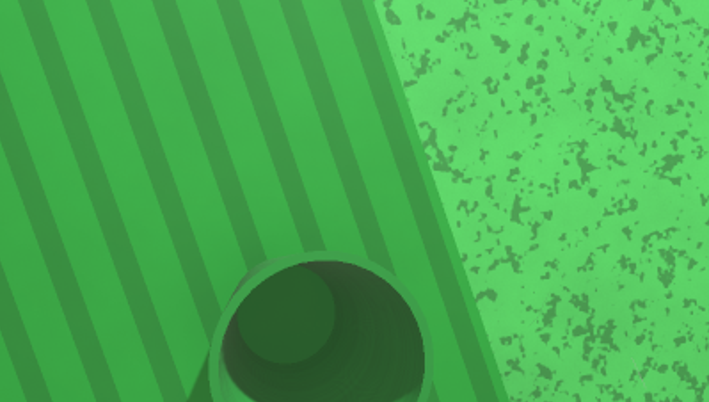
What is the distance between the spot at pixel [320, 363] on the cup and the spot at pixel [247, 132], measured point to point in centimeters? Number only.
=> 10.5
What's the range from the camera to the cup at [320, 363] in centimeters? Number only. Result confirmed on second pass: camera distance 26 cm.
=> 26
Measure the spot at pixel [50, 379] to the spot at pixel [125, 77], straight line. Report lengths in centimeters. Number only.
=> 13.2
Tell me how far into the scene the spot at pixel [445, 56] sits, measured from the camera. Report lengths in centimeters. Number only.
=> 29
